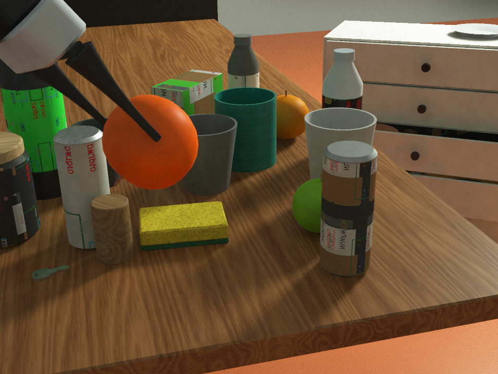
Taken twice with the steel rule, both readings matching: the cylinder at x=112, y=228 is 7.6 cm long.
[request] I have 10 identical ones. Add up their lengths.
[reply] 76 cm.
